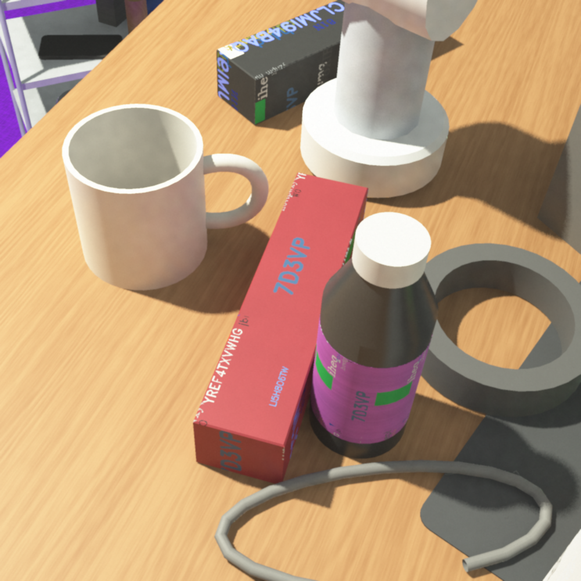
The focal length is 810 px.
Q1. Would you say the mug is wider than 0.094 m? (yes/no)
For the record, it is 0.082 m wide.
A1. No.

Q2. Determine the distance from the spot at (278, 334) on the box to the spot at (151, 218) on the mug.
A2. It comes to 0.075 m.

